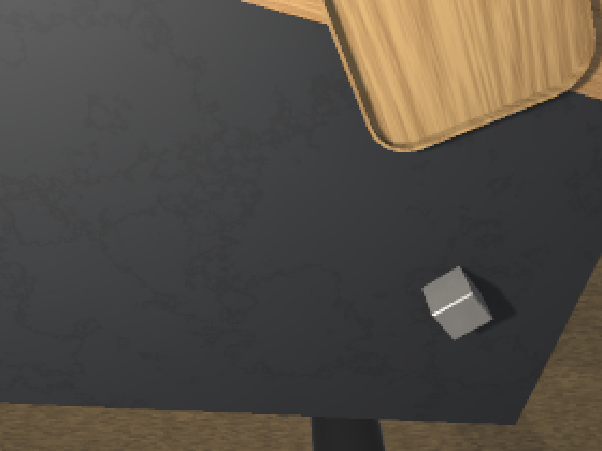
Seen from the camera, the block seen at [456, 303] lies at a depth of 39.9 cm.
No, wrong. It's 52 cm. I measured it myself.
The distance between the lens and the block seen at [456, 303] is 52 cm.
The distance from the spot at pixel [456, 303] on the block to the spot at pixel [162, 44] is 35 cm.
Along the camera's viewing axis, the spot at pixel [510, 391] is 65.8 cm out.
